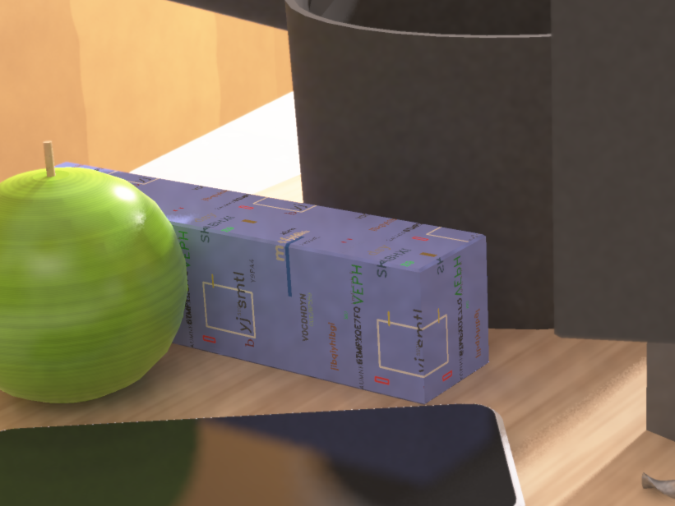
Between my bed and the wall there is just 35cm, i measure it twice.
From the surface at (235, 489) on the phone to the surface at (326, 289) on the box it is 8.9cm.
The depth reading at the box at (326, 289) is 51.4cm.
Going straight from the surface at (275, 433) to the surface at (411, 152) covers 11.7cm.
